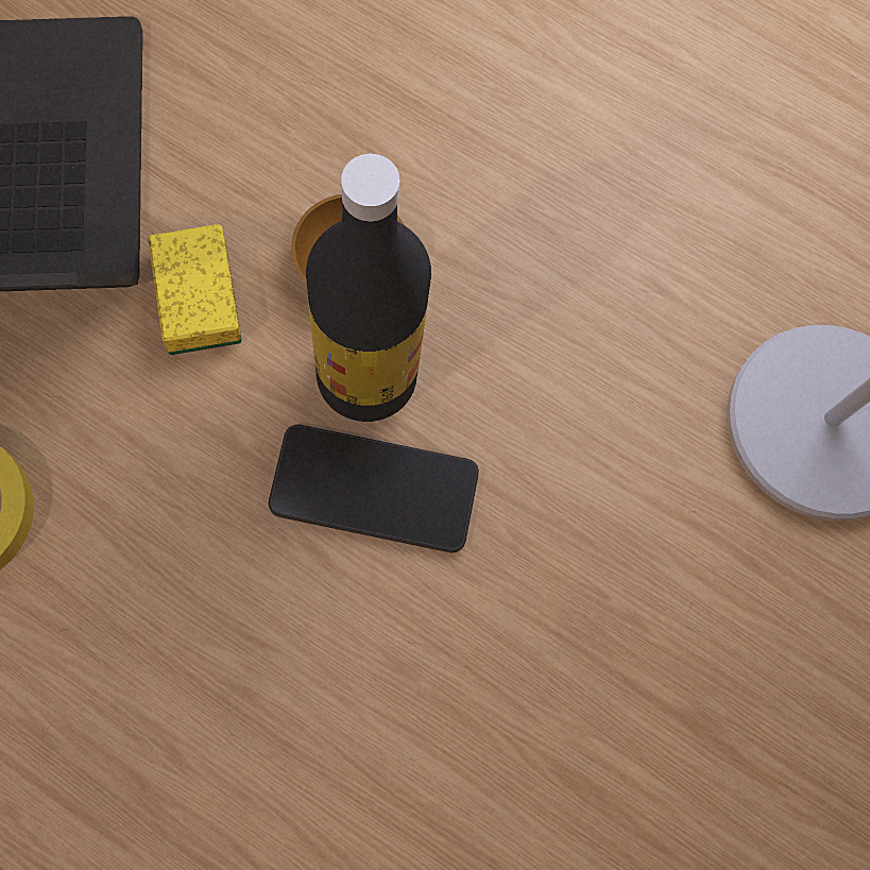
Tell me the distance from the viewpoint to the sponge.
888 mm

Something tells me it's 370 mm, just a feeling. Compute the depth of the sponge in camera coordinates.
888 mm

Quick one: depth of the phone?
871 mm

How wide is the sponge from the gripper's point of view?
56 mm

